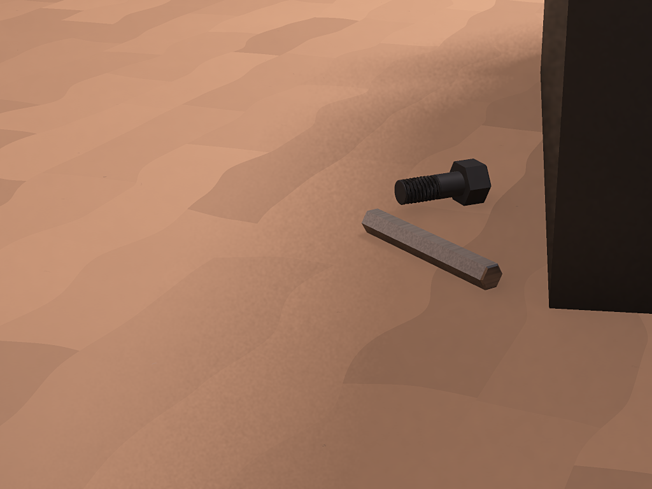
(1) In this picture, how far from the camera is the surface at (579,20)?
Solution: Around 296 millimetres.
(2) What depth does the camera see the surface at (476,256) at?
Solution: Around 338 millimetres.
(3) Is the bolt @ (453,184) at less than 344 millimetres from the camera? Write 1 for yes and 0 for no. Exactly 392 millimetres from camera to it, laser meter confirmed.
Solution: 0.
